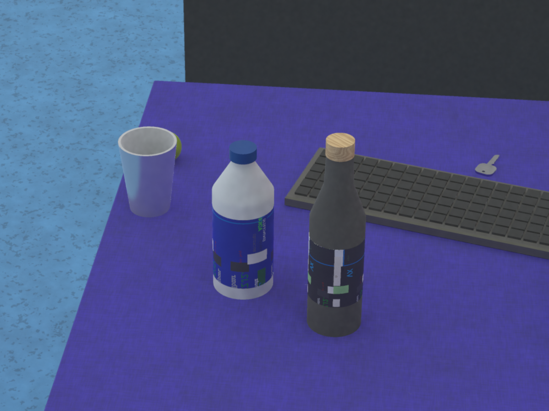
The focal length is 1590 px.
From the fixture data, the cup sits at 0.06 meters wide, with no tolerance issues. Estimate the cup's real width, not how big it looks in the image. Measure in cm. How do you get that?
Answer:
Physical span = 6.0 cm (as stated)
So the width is 6.0 cm.
